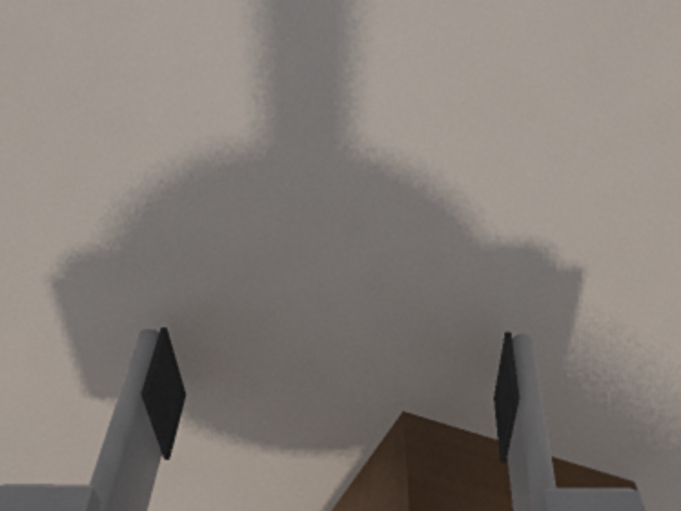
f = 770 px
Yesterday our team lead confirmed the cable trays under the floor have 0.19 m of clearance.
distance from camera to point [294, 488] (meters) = 0.181
